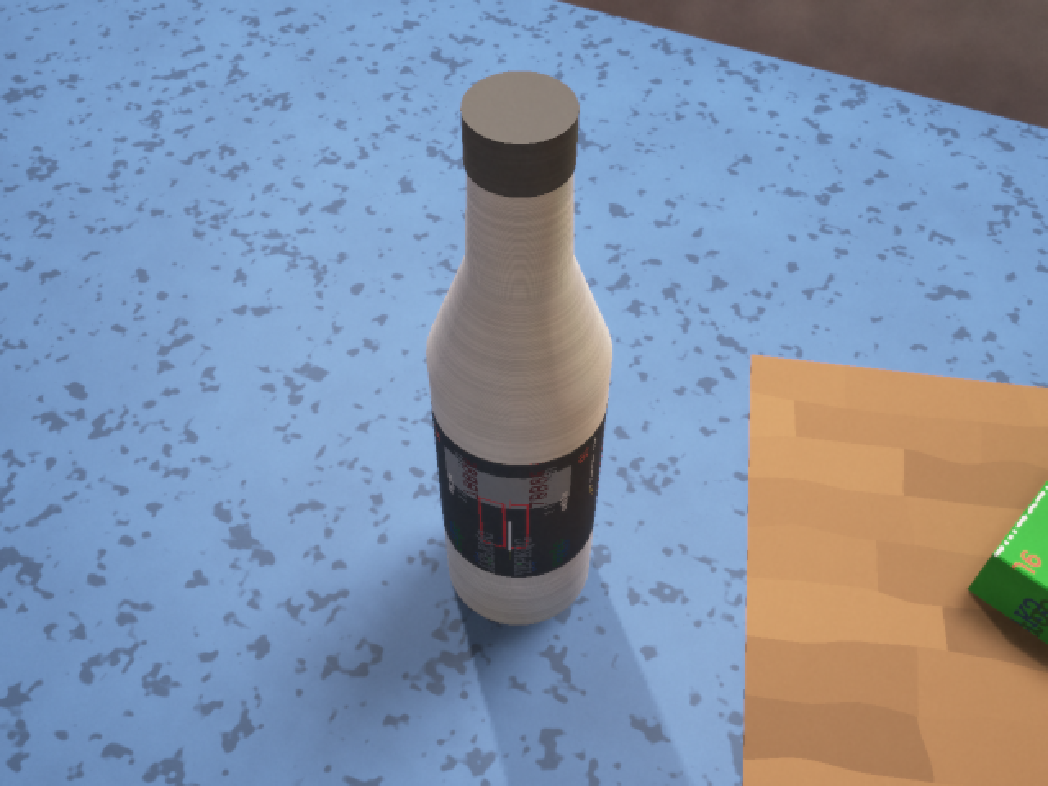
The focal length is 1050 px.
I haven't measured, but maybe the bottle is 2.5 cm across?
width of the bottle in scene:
5.8 cm
